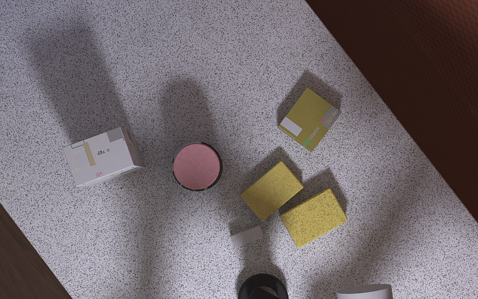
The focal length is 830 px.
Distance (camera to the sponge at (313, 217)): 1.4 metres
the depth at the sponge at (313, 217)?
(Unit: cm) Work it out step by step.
Distance ≈ 140.0 cm (as stated)
No estimate is needed, so the answer is 140.0 cm.
